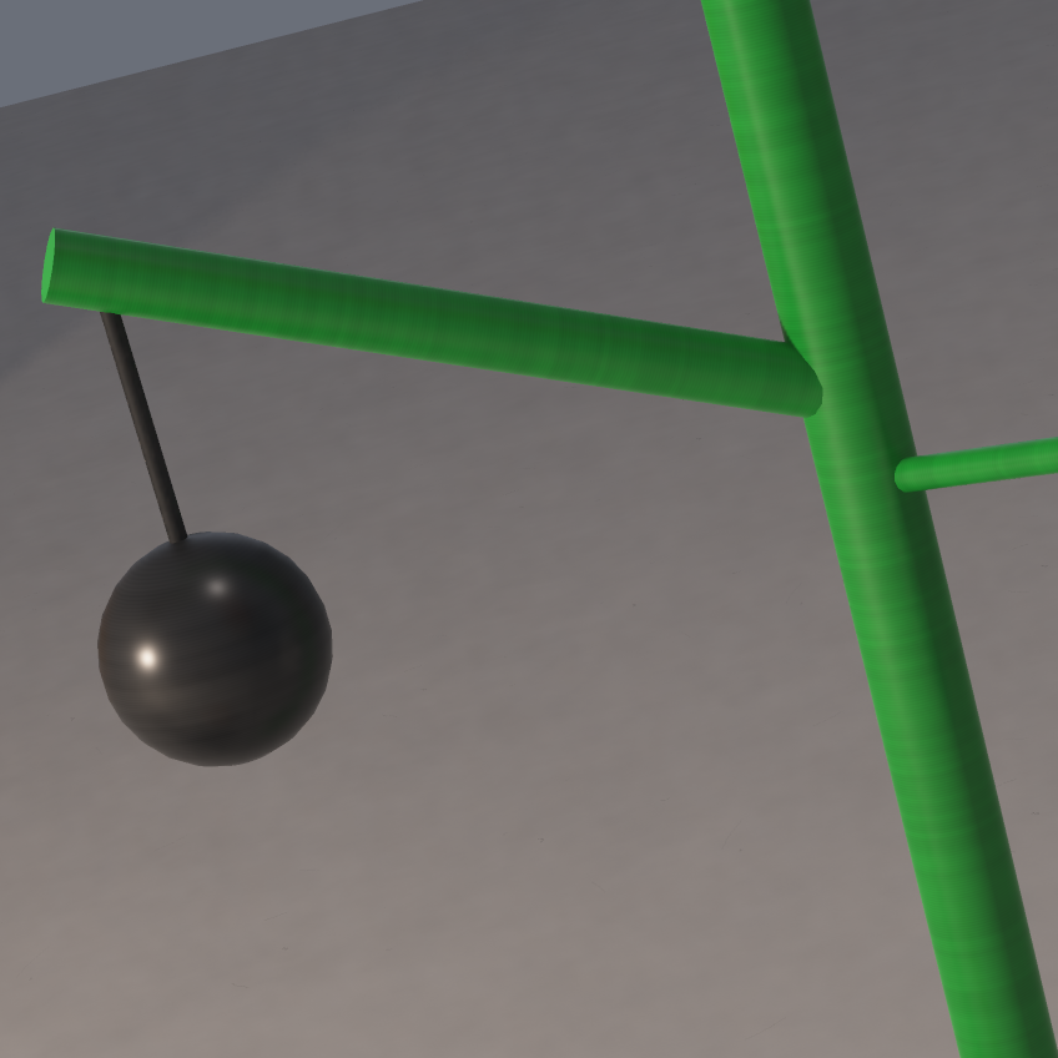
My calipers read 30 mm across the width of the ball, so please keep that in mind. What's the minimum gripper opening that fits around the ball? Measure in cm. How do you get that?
Actual span = 3.0 cm (from the question)
So the width is 3.0 cm.
